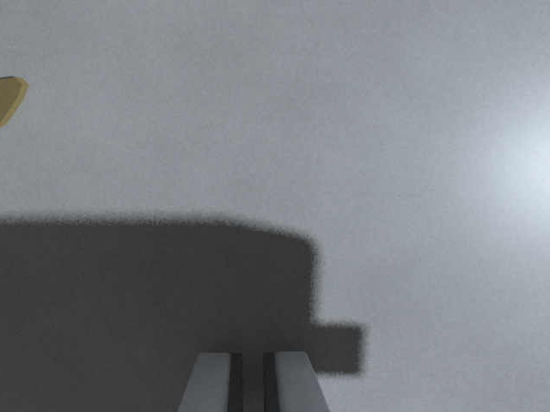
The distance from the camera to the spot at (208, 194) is 9.7 cm.
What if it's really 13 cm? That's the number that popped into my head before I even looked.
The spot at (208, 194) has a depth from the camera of 9.7 cm.
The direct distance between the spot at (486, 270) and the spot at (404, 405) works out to 3.6 cm.
